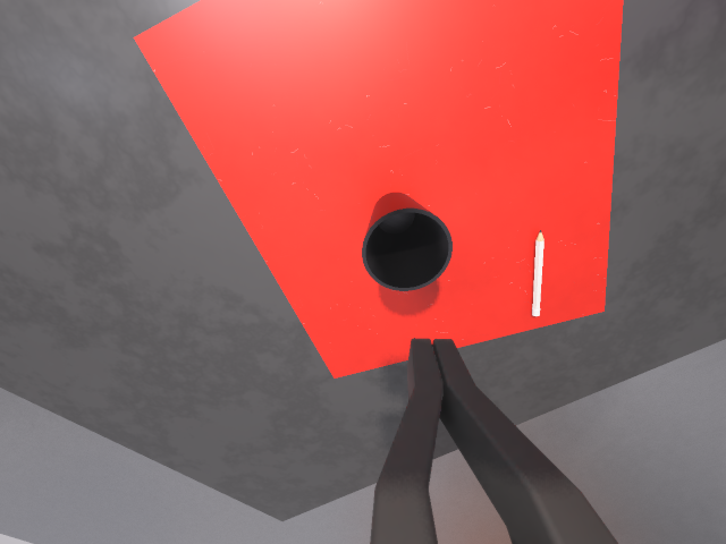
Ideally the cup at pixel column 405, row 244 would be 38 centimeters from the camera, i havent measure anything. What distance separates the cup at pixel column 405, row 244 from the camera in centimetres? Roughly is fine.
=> 28 centimeters
